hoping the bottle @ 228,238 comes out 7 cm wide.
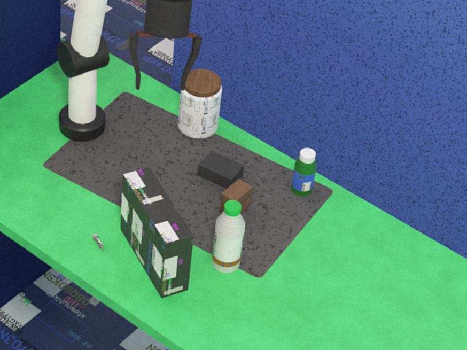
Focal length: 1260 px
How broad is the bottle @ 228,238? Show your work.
Depth ≈ 228.6 cm
Edge pixels: (214, 234), (243, 238)
Span in pixels = √((243 - 214)² + (238 - 234)²) = 29 px
Physical span = depth · span in pixels / focal length = 228.6 · 29 / 1260 = 5.3 cm
